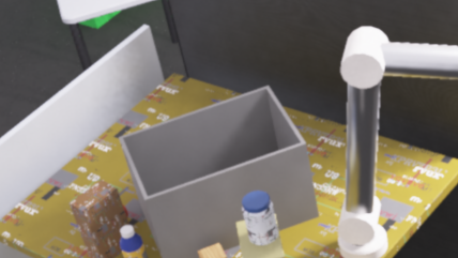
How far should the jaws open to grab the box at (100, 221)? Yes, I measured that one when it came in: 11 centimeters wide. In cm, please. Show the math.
Real span = 11.0 cm (your figure)
No estimate is needed, so the answer is 11.0 cm.
